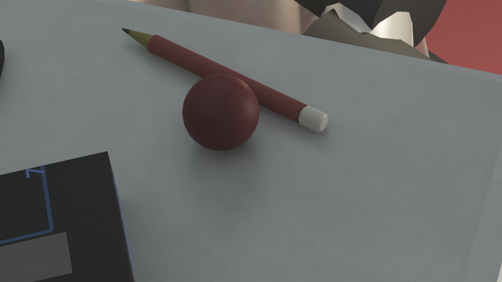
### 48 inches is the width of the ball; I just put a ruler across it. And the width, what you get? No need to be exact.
48 inches can't be right. It looks like about 1 inch.

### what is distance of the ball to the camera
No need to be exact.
Estimated at 16 inches.

